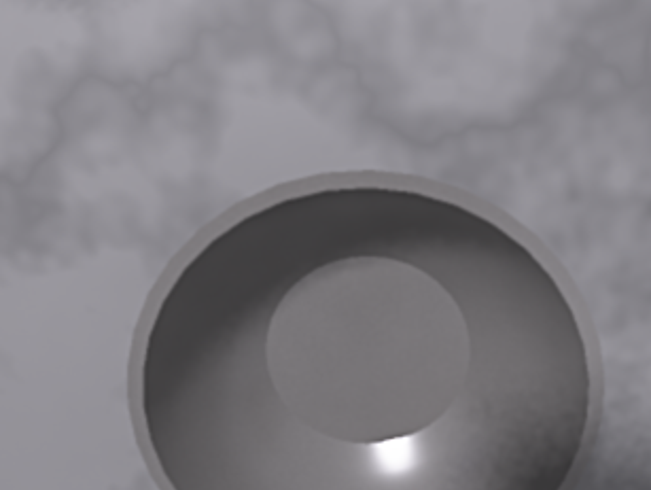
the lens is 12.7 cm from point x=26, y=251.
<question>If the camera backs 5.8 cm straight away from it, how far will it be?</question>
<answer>18.5 cm</answer>
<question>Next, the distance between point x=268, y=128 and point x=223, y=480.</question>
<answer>6.3 cm</answer>
